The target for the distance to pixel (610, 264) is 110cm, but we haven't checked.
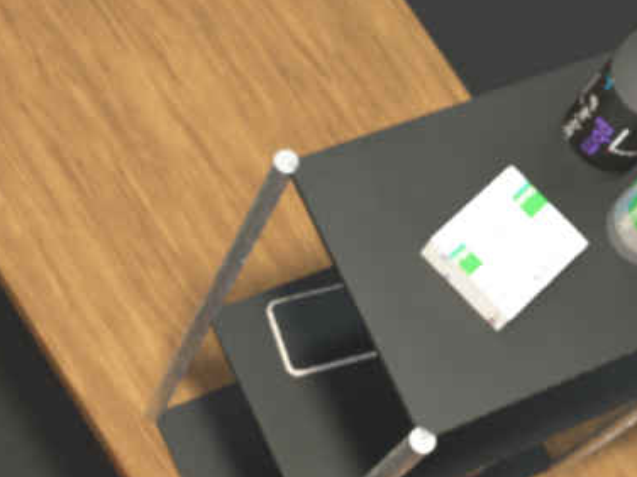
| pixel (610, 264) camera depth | 119.3cm. |
